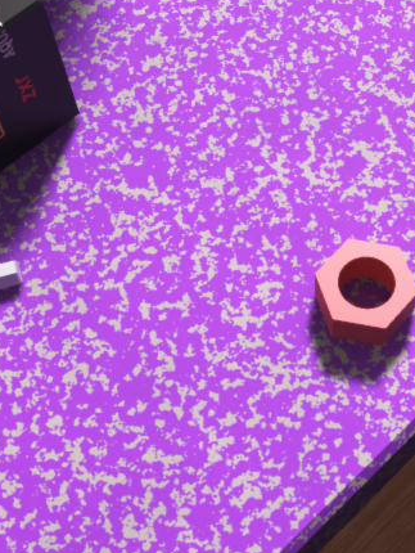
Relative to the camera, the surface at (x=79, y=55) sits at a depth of 27 cm.
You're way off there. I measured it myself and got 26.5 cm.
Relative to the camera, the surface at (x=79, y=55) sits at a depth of 26.5 cm.
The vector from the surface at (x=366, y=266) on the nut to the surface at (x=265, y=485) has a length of 5.1 cm.
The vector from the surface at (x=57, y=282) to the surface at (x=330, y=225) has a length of 6.1 cm.
